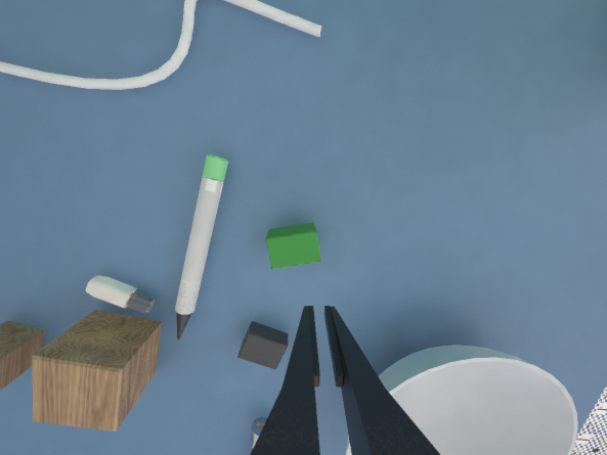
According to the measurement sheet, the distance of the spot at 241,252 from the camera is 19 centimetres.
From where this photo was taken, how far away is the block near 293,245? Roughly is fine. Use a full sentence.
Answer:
Along the camera's viewing axis, the block near 293,245 is 16 centimetres out.
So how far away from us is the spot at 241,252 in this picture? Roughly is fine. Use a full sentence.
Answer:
Seen from the camera, the spot at 241,252 lies at a depth of 19 centimetres.
